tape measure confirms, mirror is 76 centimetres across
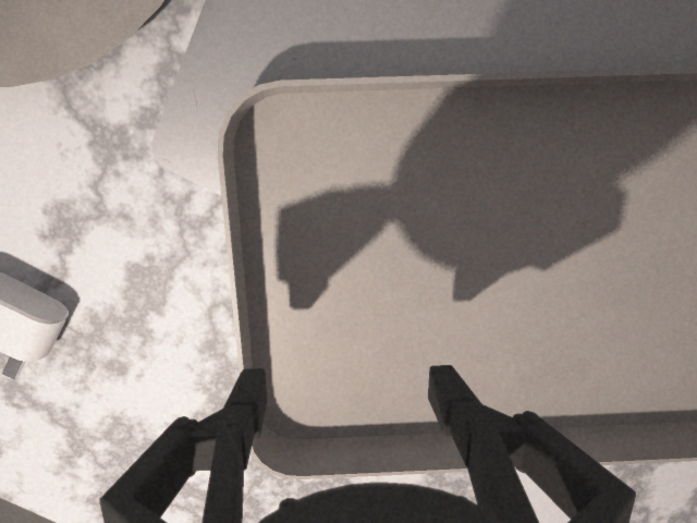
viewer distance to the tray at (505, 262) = 20.3 centimetres.
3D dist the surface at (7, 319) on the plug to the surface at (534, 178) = 24.9 centimetres.
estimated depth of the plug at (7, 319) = 16.5 centimetres.
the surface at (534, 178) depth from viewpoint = 19.2 centimetres.
